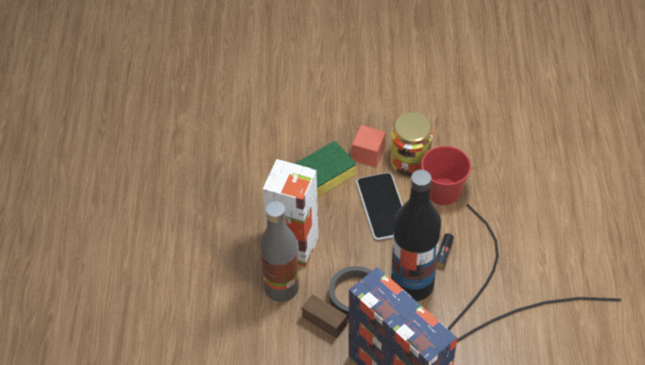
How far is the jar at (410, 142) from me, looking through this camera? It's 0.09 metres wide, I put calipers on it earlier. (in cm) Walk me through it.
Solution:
Physical size = 9.0 cm (as stated)
Opposite edges: (391, 143), (430, 145)
Apparent size = sqrt((430 - 391)^2 + (145 - 143)^2) = 39 px
Focal length ≈ 1190 px
Distance from the camera = focal length * physical size / apparent size = 1190 * 9.0 / 39 = 274.6 cm
